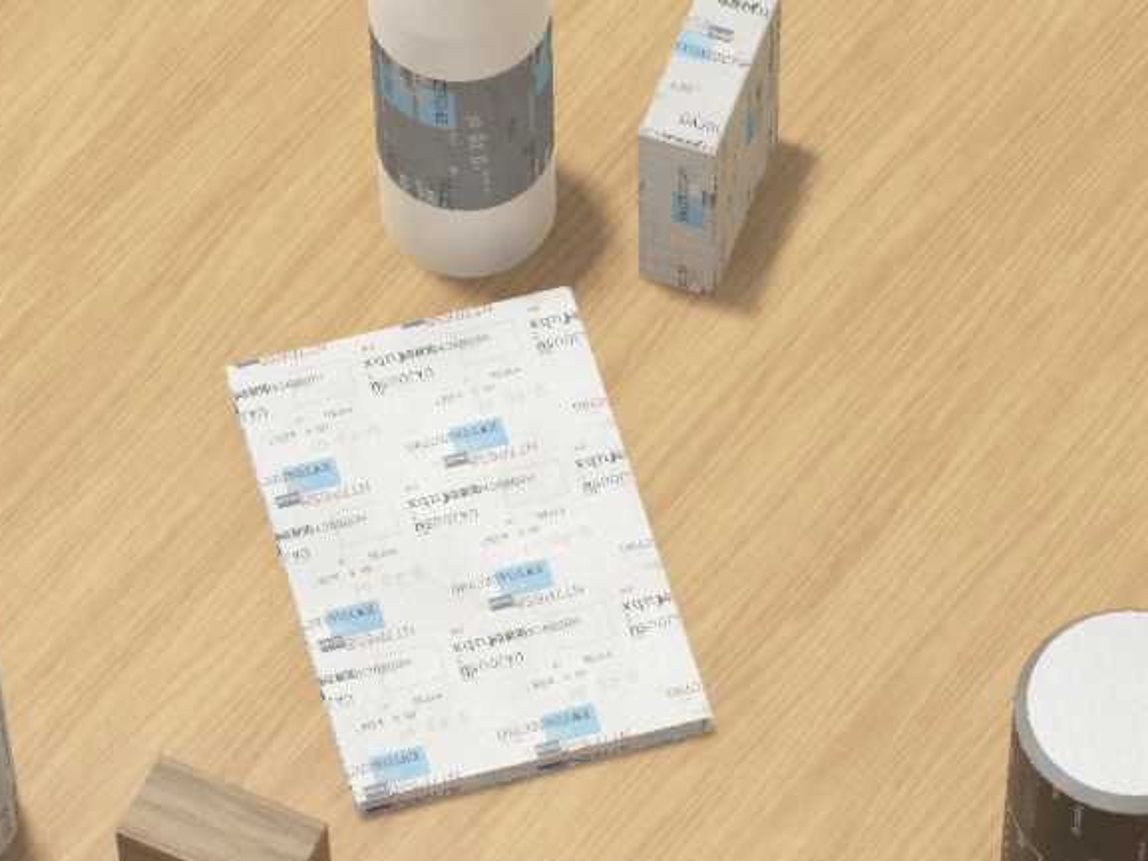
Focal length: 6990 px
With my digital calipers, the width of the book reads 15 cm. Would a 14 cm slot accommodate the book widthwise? No
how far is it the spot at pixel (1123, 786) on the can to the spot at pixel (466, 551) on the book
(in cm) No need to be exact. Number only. 34
